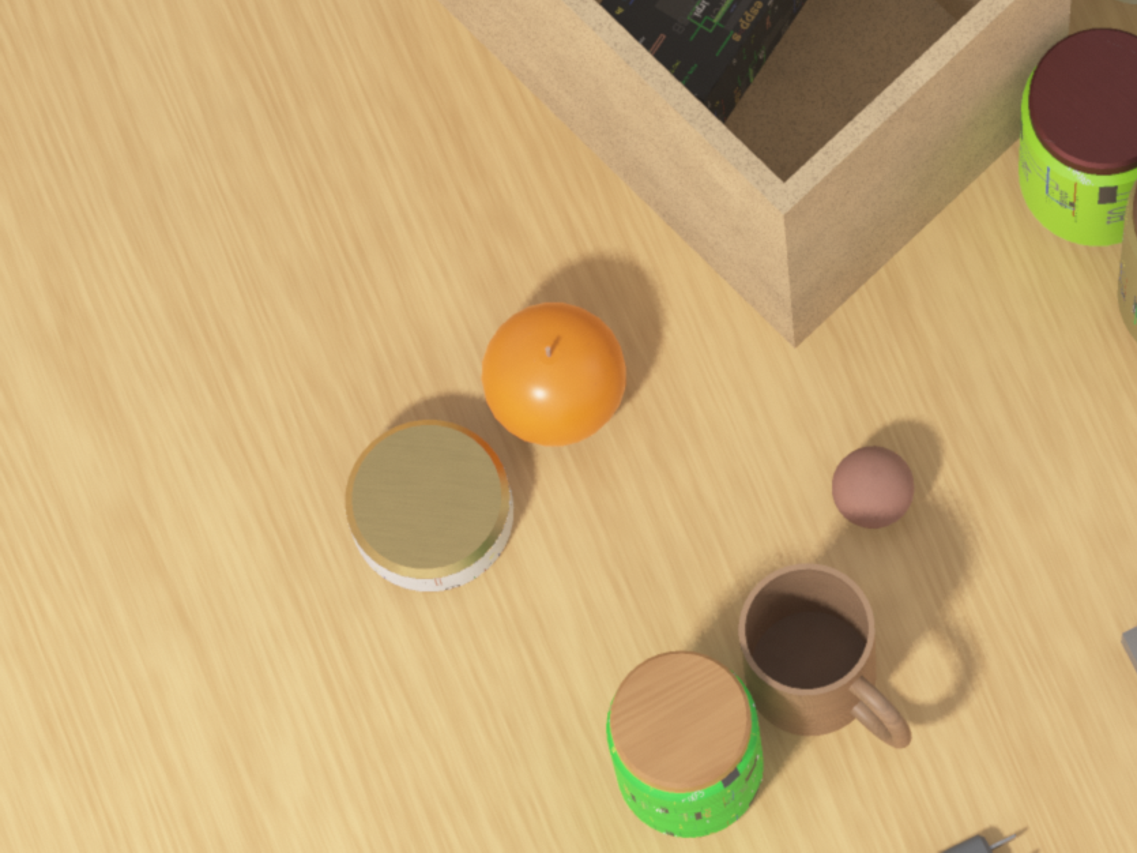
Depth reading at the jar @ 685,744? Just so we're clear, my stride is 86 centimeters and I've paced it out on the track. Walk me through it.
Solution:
Physical size ~ 7.3 cm
Edge pixels: (613, 762), (757, 726)
Apparent size = sqrt((757 - 613)**2 + (762 - 726)**2) = 148 px
Focal length ~ 5350 px
Distance from the camera = focal length * physical size / apparent size = 5350 * 7.3 / 148 = 263.9 cm
